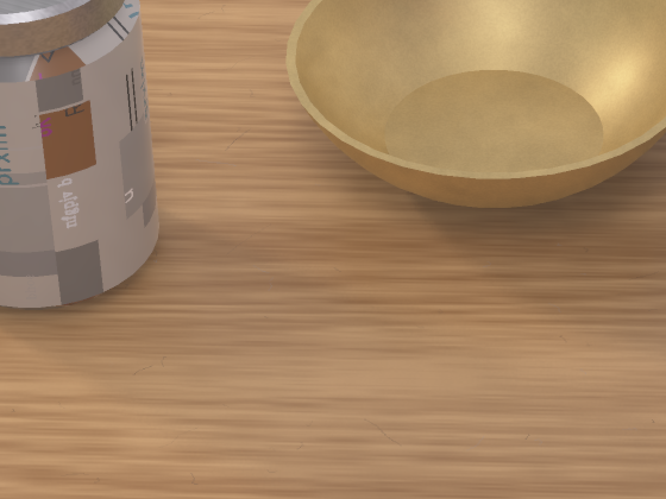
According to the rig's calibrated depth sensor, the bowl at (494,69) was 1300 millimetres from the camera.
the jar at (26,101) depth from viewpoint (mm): 1113
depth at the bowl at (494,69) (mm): 1300
